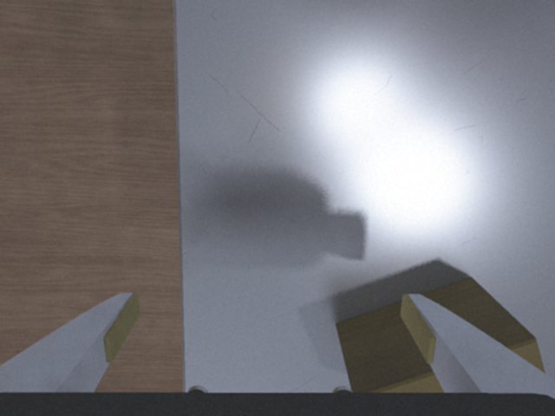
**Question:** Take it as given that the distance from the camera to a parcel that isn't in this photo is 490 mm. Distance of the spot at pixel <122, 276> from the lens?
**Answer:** 1196 mm

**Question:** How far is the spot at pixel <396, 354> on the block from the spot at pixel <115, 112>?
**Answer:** 1062 mm

